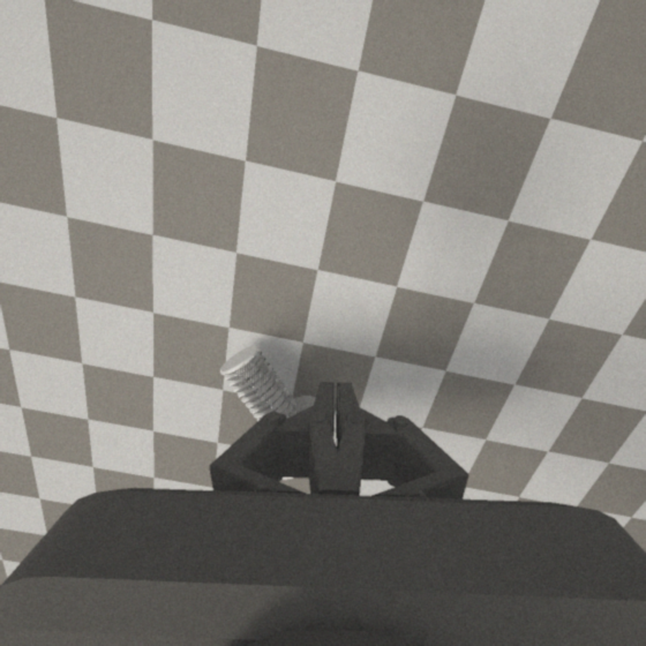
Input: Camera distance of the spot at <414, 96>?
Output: approximately 0.111 meters
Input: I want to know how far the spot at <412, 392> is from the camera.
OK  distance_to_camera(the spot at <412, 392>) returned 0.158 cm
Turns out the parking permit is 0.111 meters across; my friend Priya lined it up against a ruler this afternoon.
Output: 0.158 cm can't be right. It looks like about 0.158 meters.
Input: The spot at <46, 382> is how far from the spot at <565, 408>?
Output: approximately 0.279 meters
